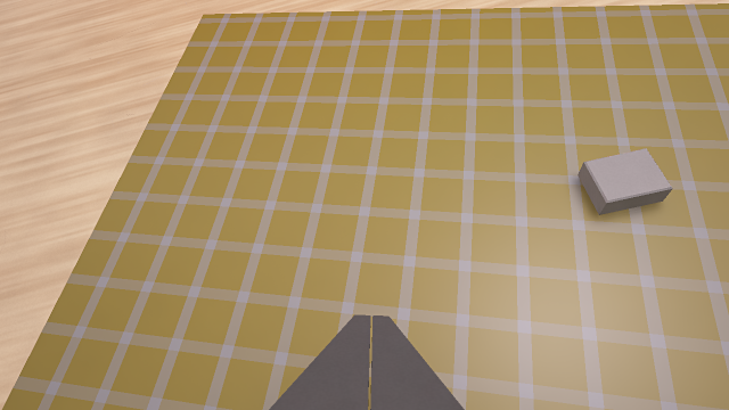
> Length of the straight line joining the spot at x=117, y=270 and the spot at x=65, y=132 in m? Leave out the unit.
0.109
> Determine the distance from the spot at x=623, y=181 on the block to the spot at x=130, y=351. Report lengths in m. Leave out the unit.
0.214
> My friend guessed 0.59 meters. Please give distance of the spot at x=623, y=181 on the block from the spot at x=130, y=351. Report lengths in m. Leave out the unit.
0.214
